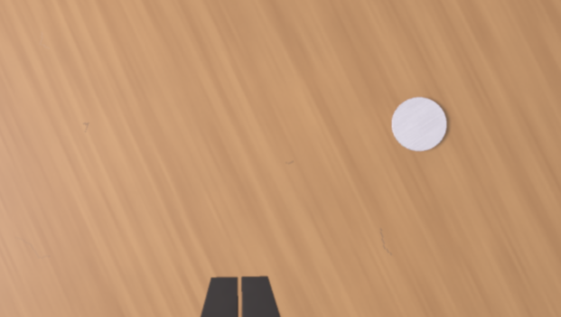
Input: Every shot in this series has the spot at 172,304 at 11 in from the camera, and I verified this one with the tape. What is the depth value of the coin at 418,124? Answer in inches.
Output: 11 in.
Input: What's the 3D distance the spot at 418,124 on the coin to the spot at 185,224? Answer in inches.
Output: 4.3 in.
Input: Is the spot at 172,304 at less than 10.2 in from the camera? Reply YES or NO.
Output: NO.
